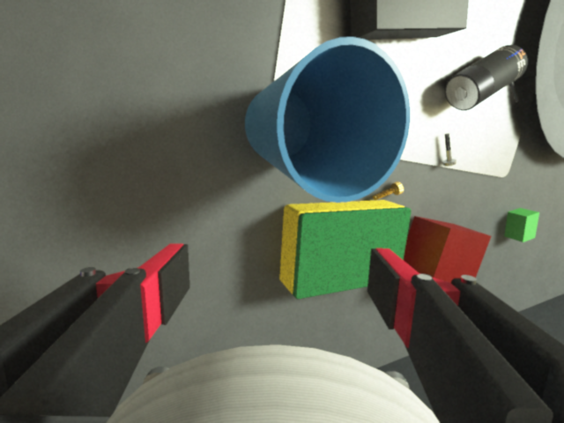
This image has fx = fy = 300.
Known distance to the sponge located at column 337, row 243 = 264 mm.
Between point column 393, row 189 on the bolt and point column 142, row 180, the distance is 234 mm.
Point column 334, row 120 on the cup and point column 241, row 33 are 95 mm apart.
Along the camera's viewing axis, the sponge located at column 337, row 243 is 264 mm out.
